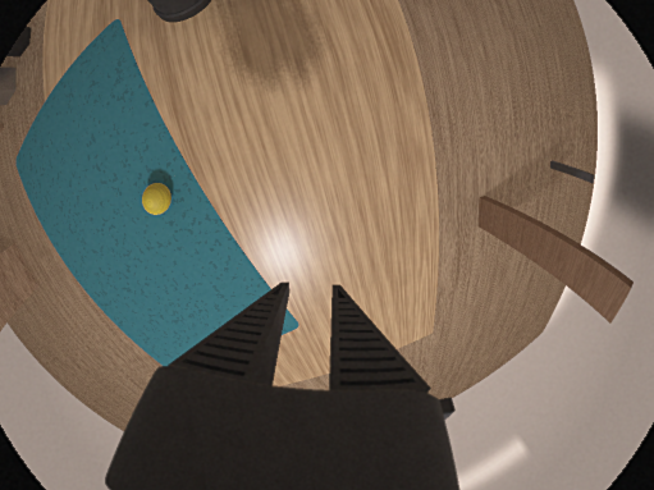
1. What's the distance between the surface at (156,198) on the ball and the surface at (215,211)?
Just about 87 millimetres.
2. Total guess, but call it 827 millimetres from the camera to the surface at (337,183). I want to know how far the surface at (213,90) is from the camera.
The surface at (213,90) sits about 223 millimetres away.
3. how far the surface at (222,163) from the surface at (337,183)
161 millimetres or so.
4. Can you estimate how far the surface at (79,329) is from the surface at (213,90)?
Around 2407 millimetres, point to point.
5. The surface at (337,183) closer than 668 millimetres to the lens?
yes
